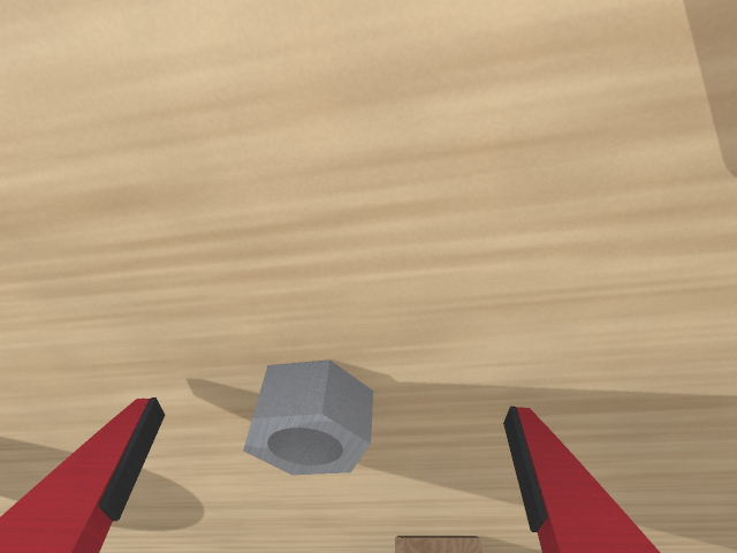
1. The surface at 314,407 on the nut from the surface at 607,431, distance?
10 cm
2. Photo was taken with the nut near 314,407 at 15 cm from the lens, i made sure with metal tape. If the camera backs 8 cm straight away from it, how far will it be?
23 cm
